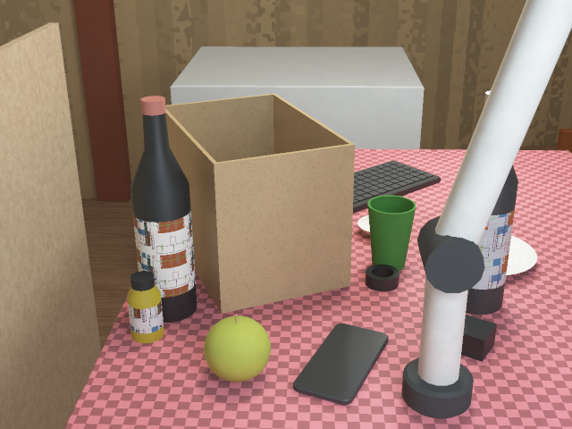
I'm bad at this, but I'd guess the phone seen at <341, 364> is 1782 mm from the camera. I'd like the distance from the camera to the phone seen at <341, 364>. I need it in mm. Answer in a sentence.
That's 887 mm.
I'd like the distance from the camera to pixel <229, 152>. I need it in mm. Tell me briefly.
Roughly 1248 mm from the viewpoint.
